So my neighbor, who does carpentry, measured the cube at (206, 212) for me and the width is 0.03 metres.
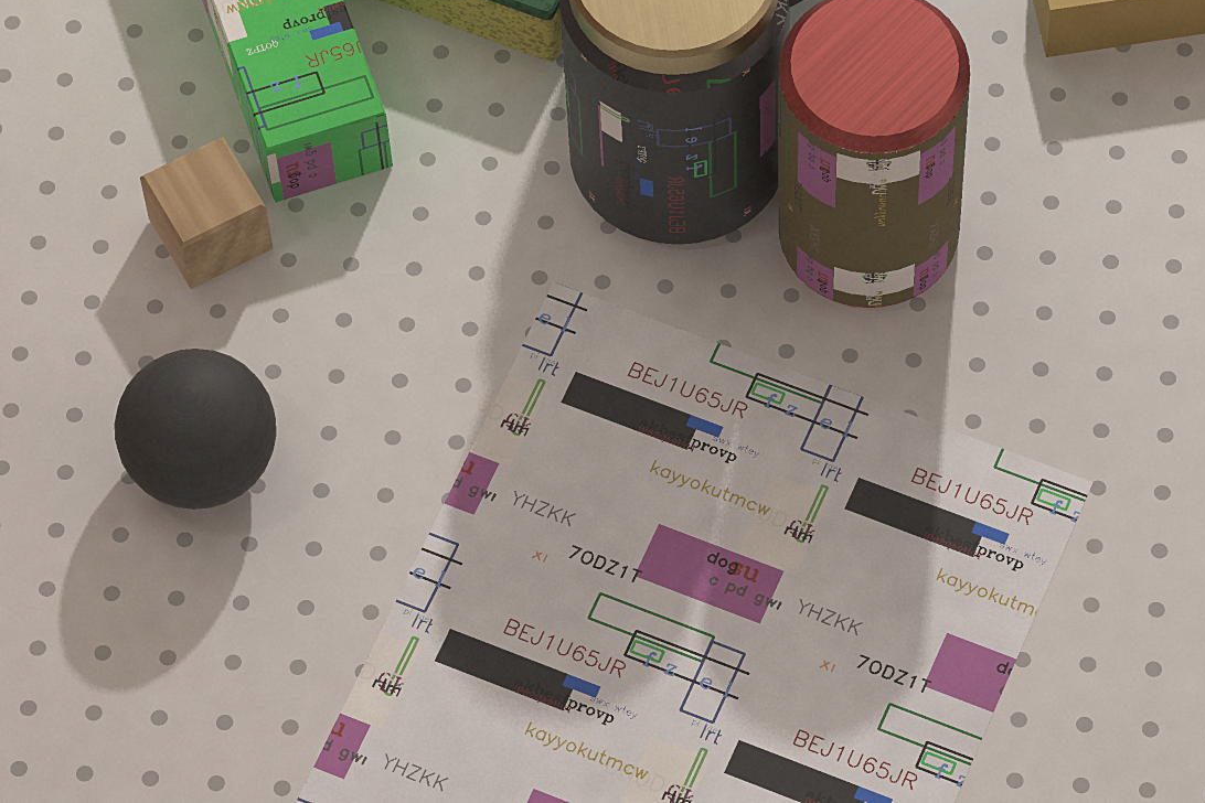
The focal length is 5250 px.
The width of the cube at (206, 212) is 0.03 metres.
